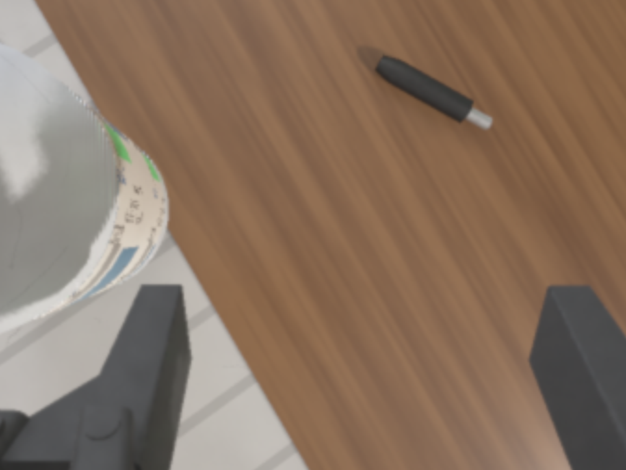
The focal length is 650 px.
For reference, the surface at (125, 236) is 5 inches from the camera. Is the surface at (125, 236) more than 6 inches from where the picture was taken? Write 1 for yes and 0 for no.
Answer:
0
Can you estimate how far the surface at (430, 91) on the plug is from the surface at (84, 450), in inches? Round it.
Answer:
6
